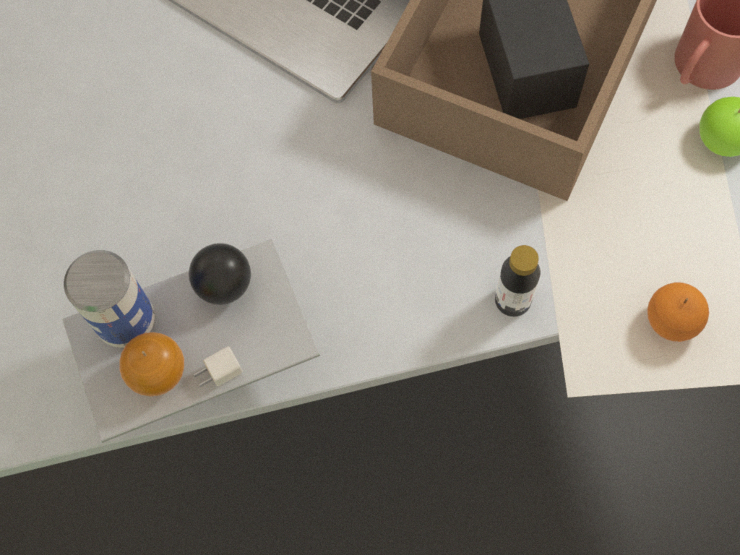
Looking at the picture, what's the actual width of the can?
roughly 6.3 cm
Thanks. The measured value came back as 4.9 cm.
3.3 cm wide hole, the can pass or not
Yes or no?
No.
